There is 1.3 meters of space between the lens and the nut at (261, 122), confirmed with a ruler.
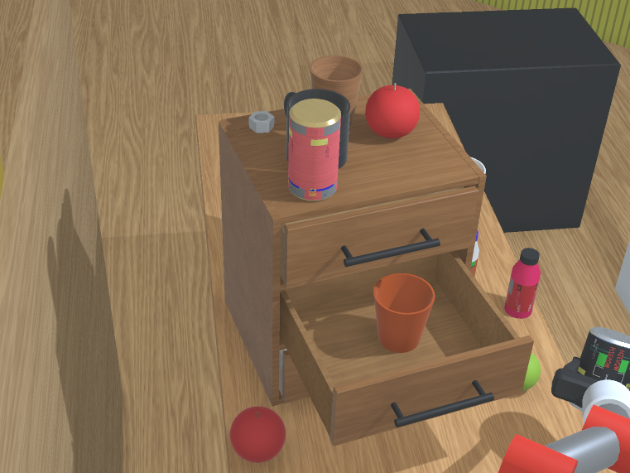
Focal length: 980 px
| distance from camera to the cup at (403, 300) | 1.31 meters |
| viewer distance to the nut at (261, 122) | 1.3 meters |
